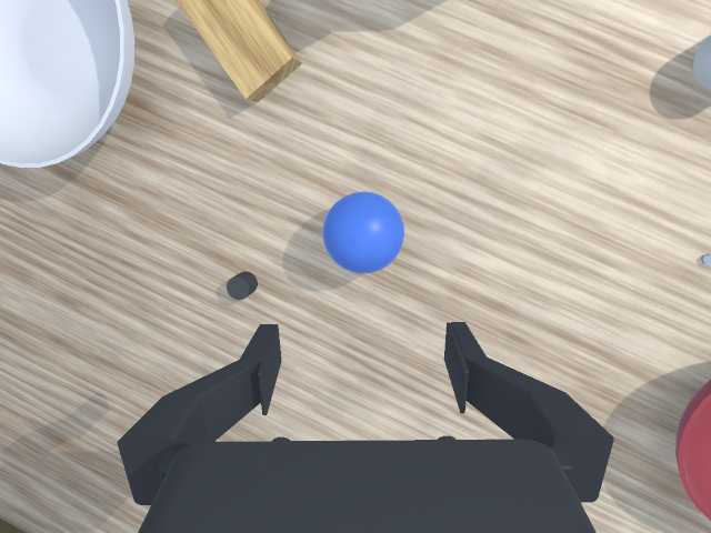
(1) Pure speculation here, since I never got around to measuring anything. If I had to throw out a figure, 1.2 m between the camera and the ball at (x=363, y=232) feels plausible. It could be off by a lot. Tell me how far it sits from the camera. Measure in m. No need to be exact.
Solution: 0.28
